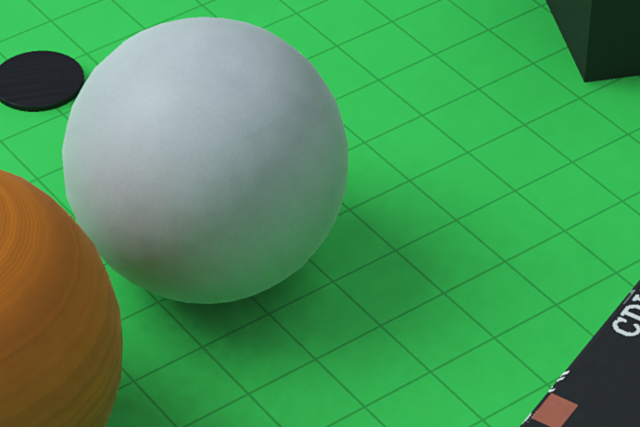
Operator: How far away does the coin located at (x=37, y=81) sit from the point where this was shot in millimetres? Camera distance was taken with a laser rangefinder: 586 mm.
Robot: 586
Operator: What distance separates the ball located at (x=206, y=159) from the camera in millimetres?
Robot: 478
